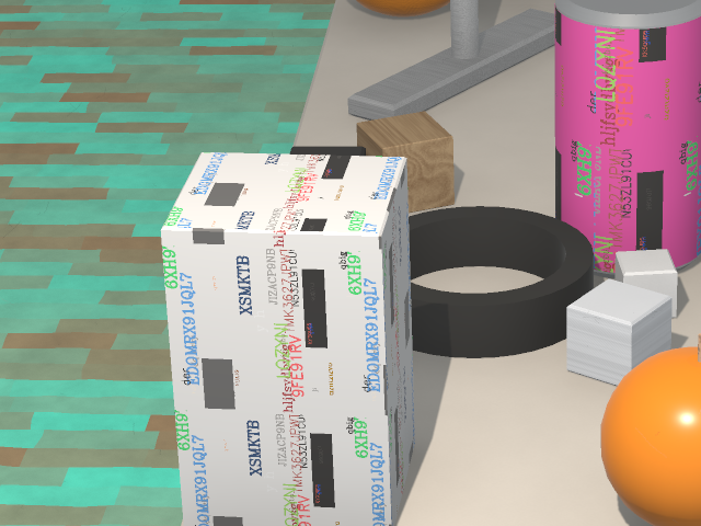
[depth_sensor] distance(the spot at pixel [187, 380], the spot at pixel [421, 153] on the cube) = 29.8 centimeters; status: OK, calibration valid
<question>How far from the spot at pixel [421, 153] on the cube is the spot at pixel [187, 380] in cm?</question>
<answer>I get 29.8 centimeters.</answer>
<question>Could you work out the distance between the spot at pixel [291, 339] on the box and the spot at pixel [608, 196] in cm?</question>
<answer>24.6 centimeters</answer>
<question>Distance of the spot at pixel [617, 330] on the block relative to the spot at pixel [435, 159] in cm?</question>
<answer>Straight line: 19.7 centimeters.</answer>
